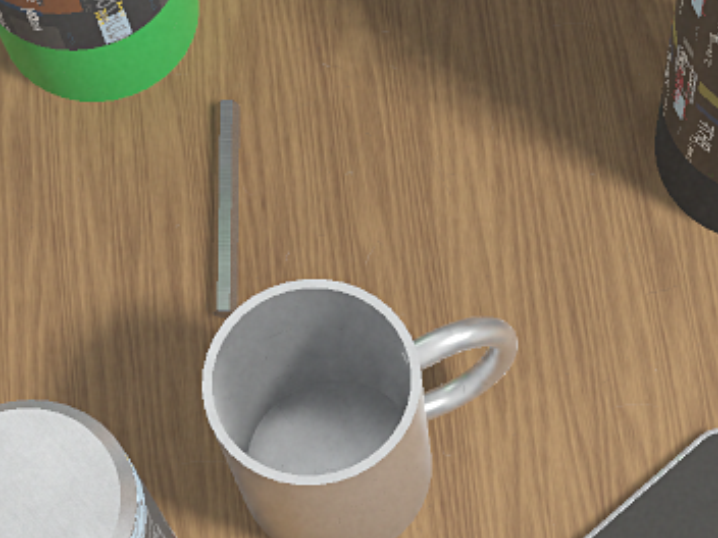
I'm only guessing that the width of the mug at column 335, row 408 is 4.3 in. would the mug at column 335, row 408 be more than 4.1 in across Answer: no
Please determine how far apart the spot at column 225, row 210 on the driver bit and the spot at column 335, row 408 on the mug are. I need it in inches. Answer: 3.4
